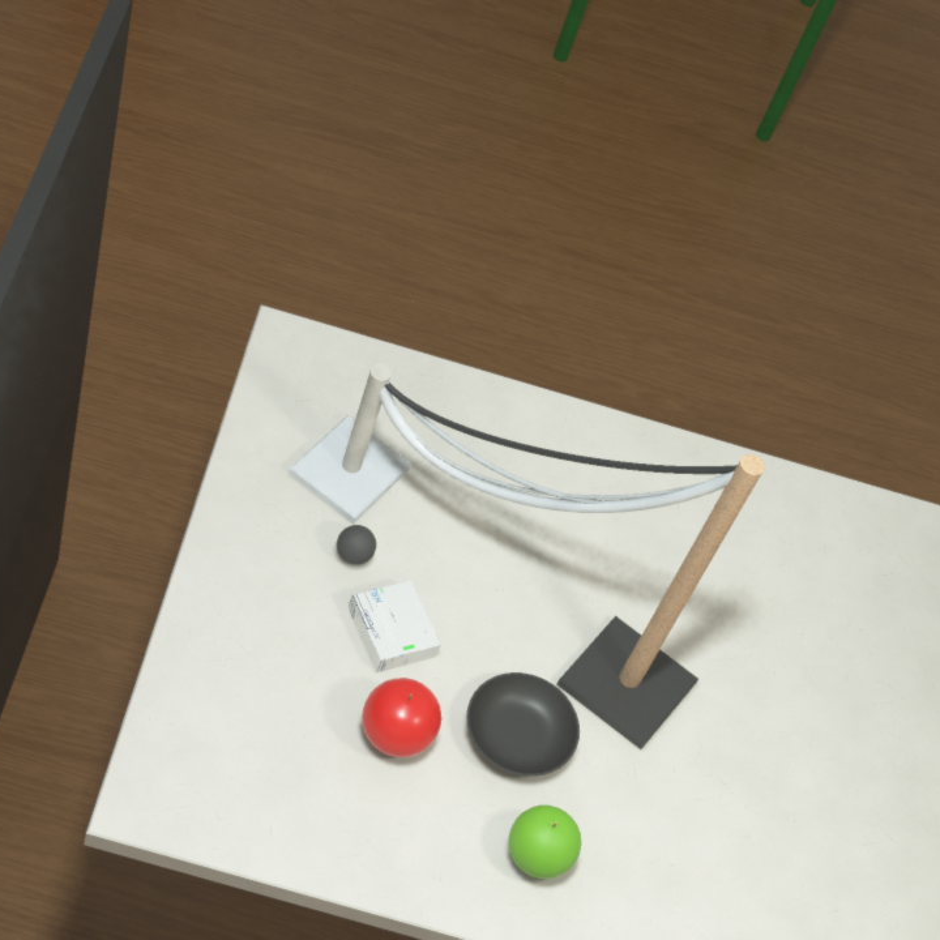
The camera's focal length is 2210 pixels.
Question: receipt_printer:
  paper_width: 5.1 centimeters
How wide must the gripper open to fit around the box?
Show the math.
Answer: Distance from the camera ≈ 230.1 cm
Endpoints: (361, 640), (425, 612)
Apparent size = √((425 - 361)² + (640 - 612)²) = 70 px
Real size = distance from the camera × apparent size / focal length = 230.1 × 70 / 2210 = 7.3 cm
